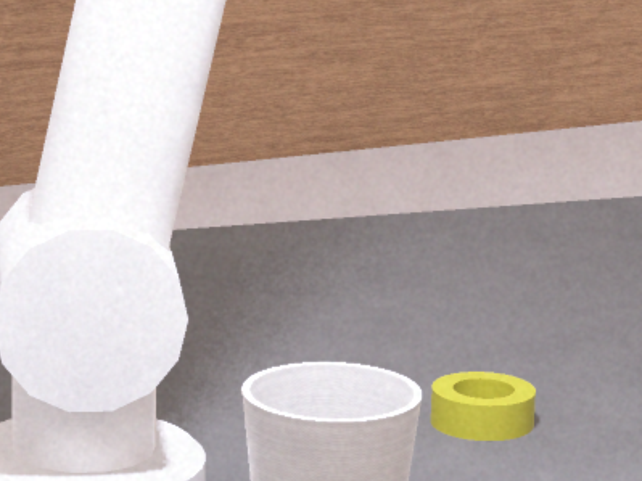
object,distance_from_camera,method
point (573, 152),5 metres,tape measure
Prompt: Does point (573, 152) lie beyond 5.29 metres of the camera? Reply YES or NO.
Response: NO

